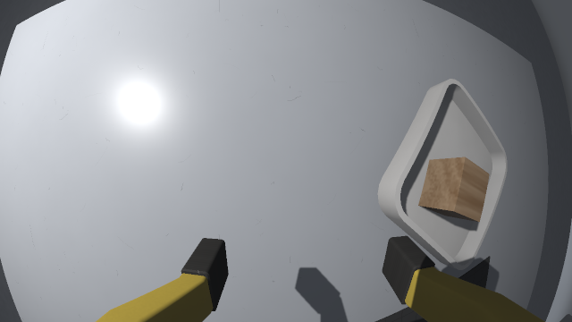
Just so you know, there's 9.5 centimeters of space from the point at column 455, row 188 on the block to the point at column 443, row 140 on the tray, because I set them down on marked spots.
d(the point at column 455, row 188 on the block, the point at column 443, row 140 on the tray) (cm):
9.5
